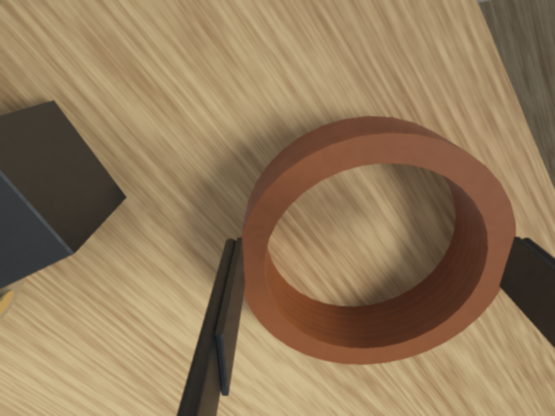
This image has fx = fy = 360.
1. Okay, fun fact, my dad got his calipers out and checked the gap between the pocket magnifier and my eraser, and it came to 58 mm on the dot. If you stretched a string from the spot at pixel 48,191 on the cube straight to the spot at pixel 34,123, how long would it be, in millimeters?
Around 23 mm.
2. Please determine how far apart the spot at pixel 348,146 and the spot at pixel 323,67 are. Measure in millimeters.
Around 32 mm.
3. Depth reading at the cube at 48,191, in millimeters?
Around 102 mm.
